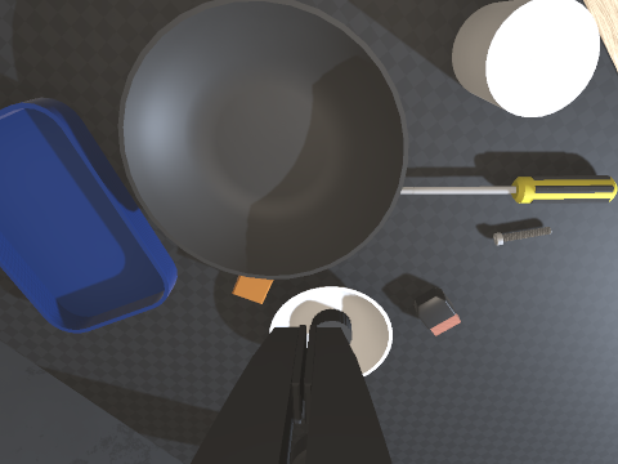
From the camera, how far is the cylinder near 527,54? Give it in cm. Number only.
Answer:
20.4
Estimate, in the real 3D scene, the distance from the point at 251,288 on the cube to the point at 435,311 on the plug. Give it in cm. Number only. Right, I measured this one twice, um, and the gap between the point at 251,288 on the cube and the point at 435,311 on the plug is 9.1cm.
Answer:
9.1
